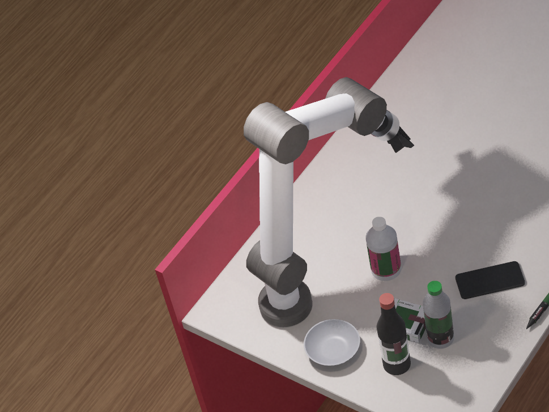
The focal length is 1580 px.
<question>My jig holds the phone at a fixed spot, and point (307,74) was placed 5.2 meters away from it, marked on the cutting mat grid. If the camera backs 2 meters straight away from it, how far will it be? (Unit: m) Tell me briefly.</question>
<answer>That comes to 7.2 meters.</answer>
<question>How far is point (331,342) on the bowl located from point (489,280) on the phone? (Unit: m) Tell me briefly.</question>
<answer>0.38 meters</answer>
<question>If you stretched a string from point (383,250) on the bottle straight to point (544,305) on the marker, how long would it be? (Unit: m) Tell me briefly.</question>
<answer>Straight line: 0.36 meters.</answer>
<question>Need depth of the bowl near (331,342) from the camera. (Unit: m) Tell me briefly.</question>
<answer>The depth is 3.42 meters.</answer>
